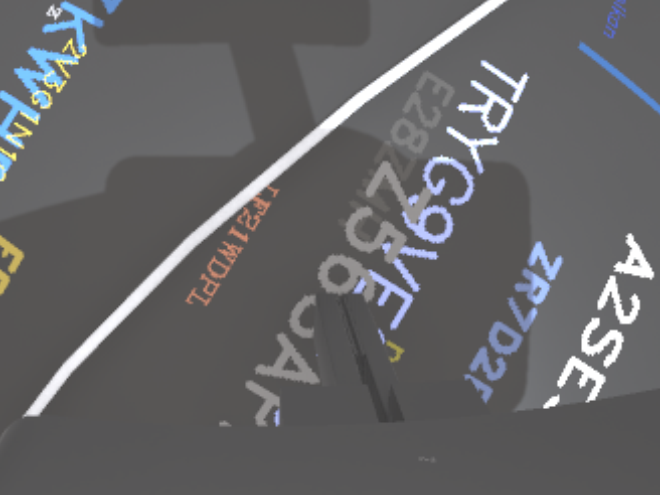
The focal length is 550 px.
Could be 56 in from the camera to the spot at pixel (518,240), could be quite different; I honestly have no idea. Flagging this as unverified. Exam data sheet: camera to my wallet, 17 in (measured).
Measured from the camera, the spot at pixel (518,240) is 6 in away.
